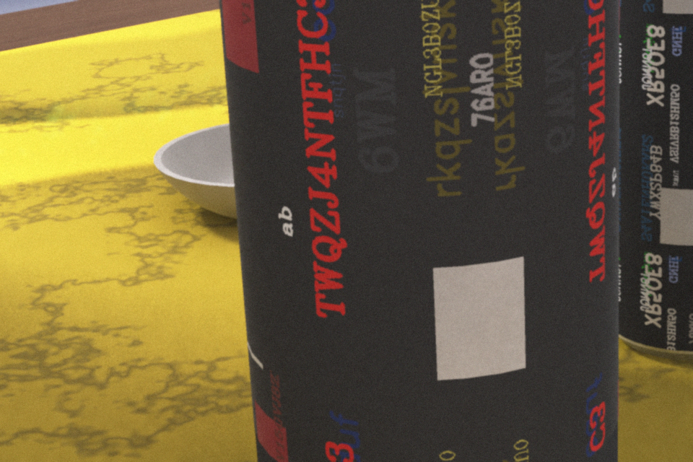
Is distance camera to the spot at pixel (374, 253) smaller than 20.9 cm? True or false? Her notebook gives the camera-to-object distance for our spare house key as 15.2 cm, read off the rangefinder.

false

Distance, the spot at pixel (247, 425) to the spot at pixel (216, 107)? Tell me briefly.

36.7 cm or so.

